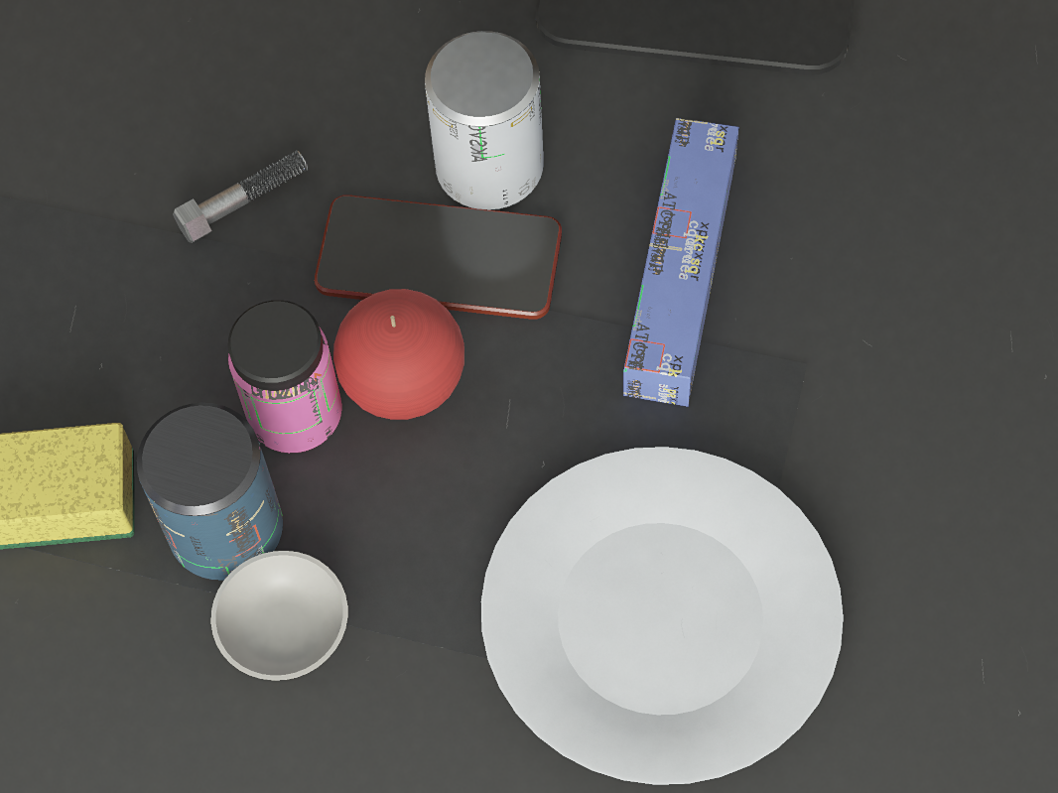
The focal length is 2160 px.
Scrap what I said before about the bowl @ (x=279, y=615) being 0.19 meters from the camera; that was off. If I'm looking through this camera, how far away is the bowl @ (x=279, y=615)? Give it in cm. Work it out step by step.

Physical size ≈ 8.3 cm
Opposite edges: (211, 615), (346, 615)
Apparent size = 346 - 211 = 135 px
Distance = focal length × physical size / apparent size = 2160 × 8.3 / 135 = 132.8 cm
